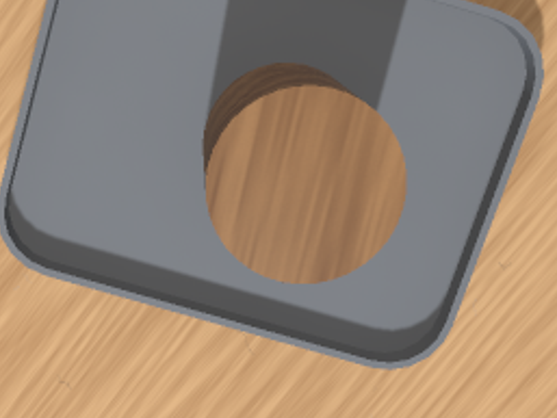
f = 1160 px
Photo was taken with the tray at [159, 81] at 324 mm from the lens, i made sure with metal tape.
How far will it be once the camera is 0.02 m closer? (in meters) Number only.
0.304

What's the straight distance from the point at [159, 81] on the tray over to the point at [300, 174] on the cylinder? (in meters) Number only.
0.074

